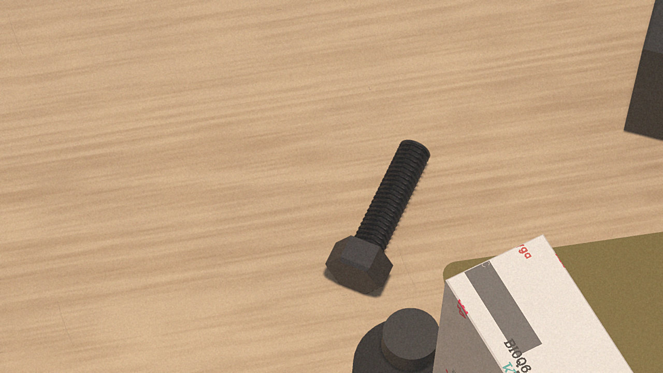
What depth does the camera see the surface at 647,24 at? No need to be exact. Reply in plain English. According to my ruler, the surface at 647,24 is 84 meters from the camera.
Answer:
It looks closer to 1.7 meters, so I'd double-check that 84 meters.
